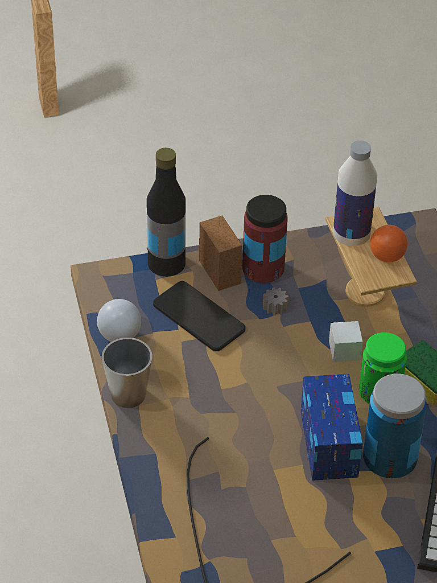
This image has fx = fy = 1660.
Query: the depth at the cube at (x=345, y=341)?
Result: Maybe 248 centimeters.
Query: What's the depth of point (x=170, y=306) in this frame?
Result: I'd estimate 257 centimeters.
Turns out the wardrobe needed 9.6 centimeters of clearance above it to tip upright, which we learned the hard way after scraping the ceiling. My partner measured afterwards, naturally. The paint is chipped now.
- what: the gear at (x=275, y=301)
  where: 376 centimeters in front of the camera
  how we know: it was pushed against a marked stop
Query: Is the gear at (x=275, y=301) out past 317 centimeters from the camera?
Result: Yes.
